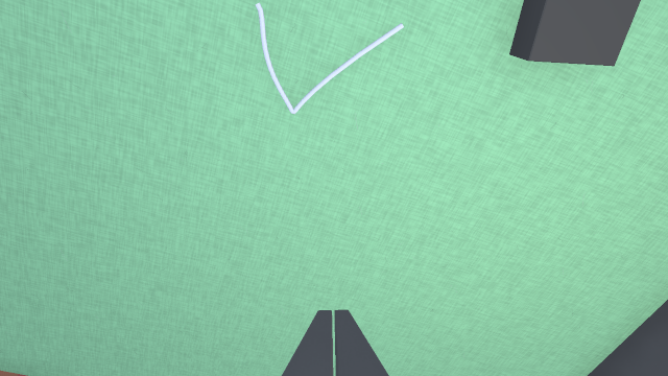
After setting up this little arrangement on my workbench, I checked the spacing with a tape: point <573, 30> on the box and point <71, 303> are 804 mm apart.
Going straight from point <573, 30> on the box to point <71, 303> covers 804 mm.
